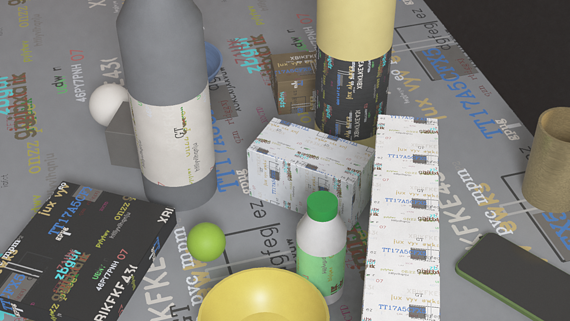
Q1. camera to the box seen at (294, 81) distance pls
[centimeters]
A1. 104.8 centimetres

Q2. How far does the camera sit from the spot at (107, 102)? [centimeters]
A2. 102.6 centimetres

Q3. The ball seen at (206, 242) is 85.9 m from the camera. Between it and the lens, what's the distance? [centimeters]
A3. About 85.9 centimetres, going by the photo. Is 85.9 m a typo?

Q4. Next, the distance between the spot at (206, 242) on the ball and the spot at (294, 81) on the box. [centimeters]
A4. 28.4 centimetres

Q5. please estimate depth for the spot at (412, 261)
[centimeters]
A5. 63.3 centimetres

